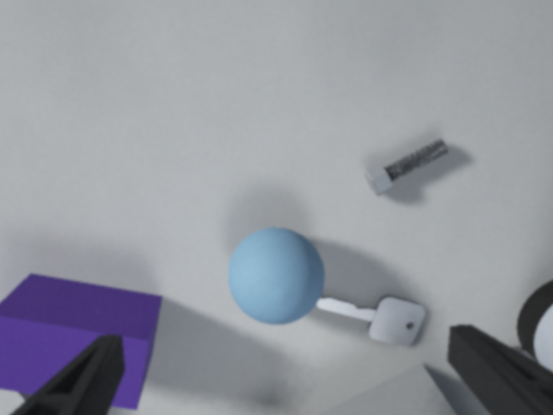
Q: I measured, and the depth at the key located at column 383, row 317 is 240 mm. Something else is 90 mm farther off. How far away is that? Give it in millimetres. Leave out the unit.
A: 330
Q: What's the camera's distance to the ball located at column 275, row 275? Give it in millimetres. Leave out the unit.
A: 188
